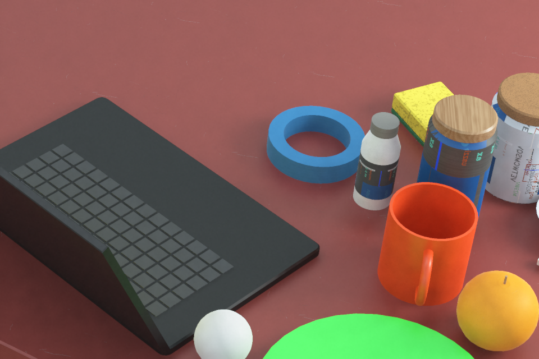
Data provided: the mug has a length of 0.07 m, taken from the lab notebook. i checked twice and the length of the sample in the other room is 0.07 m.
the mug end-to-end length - 0.07 m
